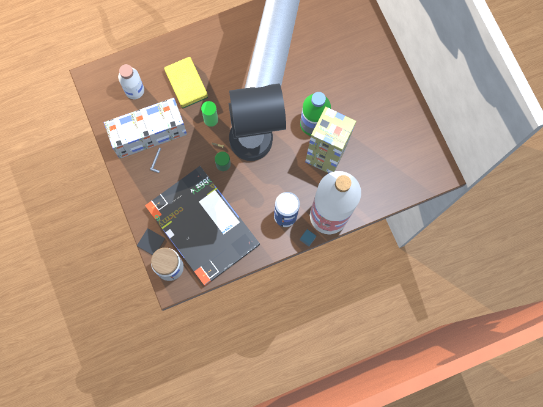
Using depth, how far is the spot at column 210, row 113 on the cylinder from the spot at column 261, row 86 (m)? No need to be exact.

The distance is about 0.5 m.

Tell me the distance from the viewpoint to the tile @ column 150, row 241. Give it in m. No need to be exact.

1.7 m or so.

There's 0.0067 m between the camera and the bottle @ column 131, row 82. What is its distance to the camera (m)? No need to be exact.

That 0.0067 m doesn't fit this picture. I'd estimate 1.7 m.

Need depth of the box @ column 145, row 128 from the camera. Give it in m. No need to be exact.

The depth is 1.7 m.

